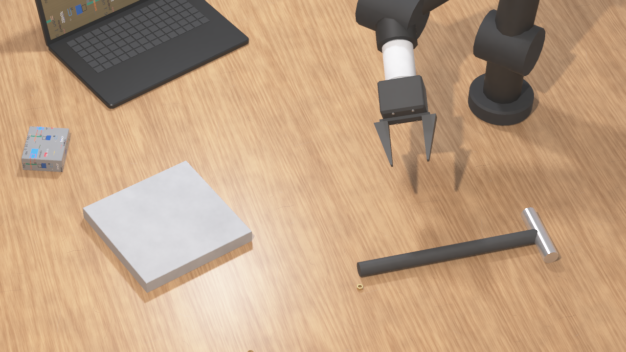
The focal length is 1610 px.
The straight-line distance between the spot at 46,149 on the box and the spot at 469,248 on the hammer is 0.78 m.
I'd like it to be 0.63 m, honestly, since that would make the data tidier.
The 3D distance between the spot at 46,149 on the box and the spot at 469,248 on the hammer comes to 0.78 m.
